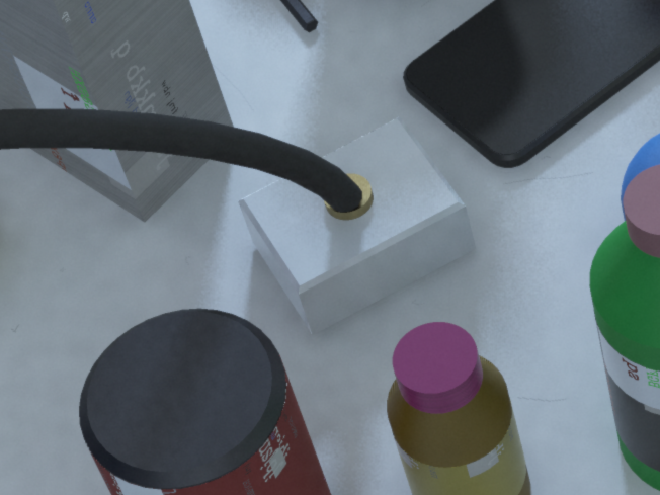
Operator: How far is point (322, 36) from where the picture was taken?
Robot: That's 109.3 cm.
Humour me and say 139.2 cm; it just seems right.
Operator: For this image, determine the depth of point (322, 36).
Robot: 109.3 cm or so.
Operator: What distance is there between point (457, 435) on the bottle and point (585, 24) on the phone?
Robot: Roughly 25.1 cm.
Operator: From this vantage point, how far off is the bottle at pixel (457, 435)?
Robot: Close to 87.4 cm.
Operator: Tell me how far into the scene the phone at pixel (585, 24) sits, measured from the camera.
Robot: 105.7 cm or so.
